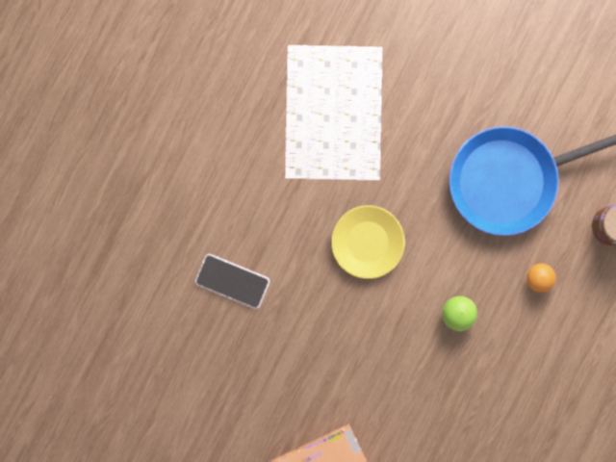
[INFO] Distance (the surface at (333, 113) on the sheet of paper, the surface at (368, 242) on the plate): 0.3 metres.
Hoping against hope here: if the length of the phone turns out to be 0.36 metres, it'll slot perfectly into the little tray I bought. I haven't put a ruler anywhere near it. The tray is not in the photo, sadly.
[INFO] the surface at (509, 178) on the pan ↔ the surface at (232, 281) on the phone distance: 0.66 metres.
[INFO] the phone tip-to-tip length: 0.15 metres.
